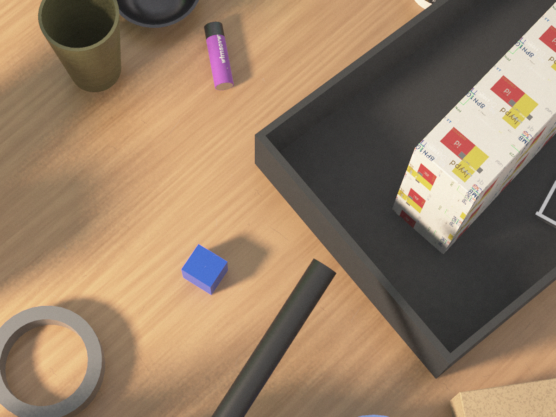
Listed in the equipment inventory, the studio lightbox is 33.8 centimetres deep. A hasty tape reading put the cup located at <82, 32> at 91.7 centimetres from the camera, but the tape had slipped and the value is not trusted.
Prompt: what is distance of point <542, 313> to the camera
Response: Close to 104.2 centimetres.

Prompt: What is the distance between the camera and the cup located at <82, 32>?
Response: Somewhere near 108.3 centimetres.

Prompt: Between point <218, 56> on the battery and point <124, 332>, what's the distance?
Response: Approximately 27.7 centimetres.

